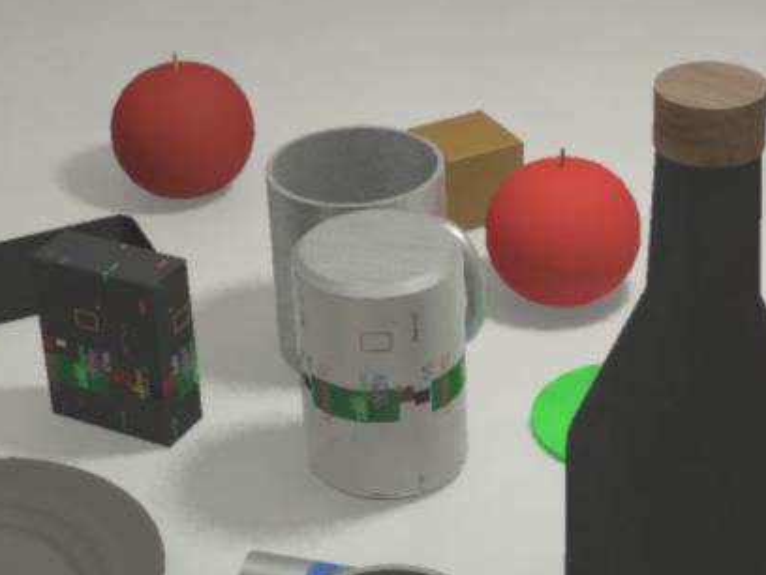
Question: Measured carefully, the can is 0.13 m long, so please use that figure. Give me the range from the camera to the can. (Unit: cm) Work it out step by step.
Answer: Actual span = 13.0 cm (as stated)
Opposite edges: (375, 209), (384, 498)
Span in the image = sqrt((384 - 375)^2 + (498 - 209)^2) = 289 px
Focal length ≈ 1960 px
Distance = focal length * actual span / span in the image = 1960 * 13.0 / 289 = 88.2 cm
